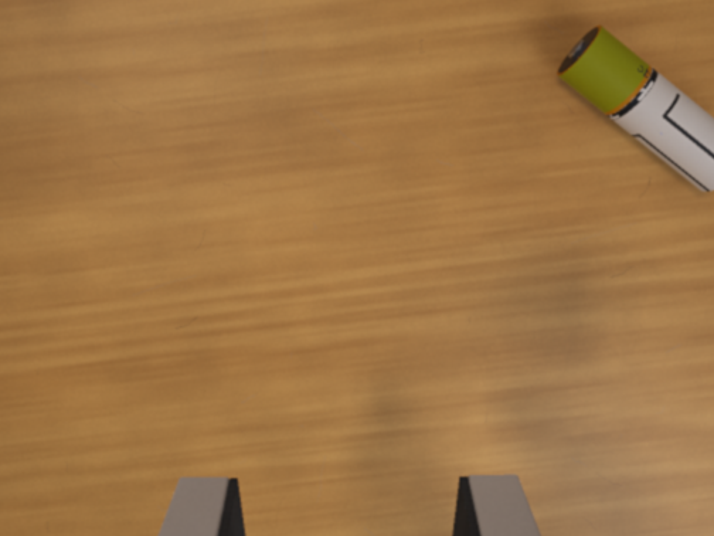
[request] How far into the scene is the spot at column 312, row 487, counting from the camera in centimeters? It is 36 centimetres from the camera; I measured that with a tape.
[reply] 36 cm.
